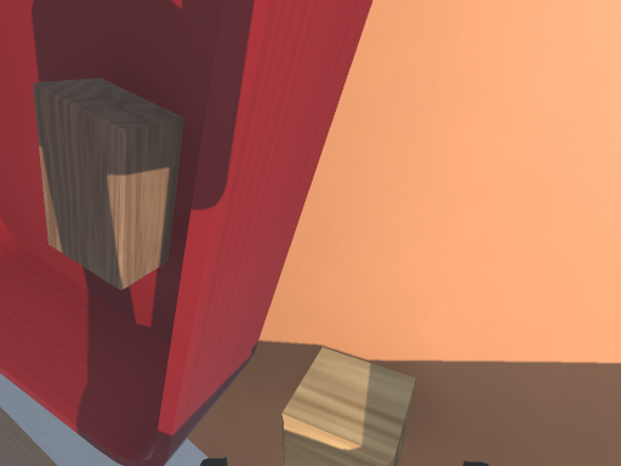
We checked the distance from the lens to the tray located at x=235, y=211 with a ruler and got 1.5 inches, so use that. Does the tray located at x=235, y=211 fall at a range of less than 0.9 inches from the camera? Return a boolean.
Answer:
false
